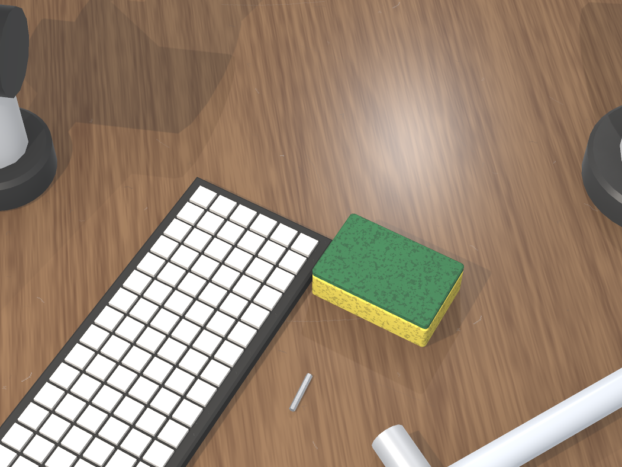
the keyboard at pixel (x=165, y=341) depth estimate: 97.6 cm
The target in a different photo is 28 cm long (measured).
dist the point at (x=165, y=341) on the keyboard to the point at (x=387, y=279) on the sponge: 17.4 cm
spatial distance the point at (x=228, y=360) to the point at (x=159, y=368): 5.1 cm
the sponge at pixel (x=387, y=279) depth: 98.6 cm
